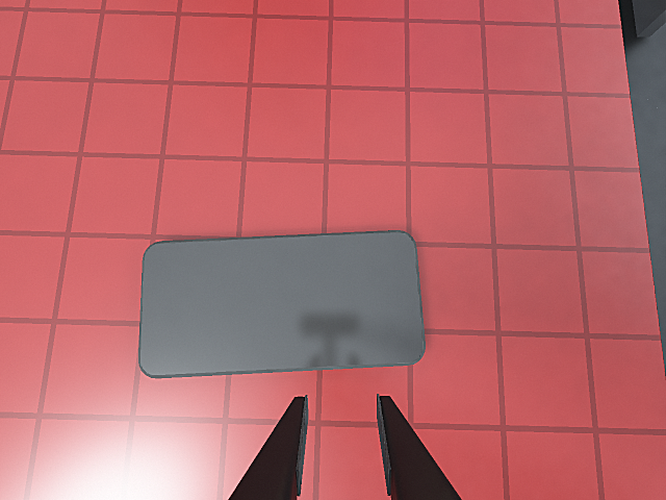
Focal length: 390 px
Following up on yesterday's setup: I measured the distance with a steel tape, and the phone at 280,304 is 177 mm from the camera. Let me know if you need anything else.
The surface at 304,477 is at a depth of 170 mm.
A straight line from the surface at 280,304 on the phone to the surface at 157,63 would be 145 mm long.
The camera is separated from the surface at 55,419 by 173 mm.
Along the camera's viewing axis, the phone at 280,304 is 177 mm out.
